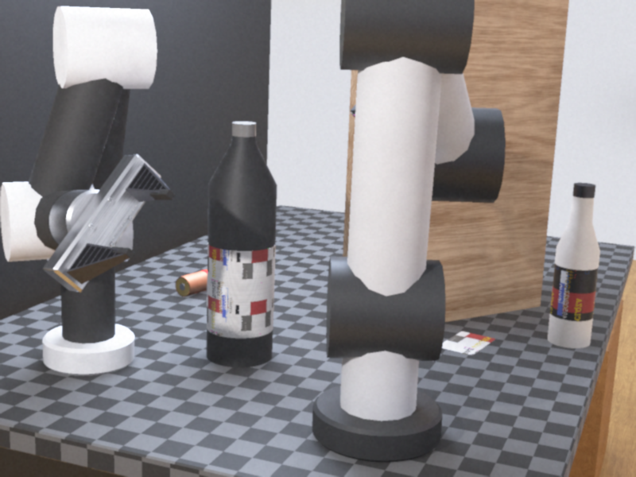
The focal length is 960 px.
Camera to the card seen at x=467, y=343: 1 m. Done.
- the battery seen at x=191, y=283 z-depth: 1.1 m
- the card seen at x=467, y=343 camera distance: 1 m
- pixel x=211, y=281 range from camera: 0.9 m
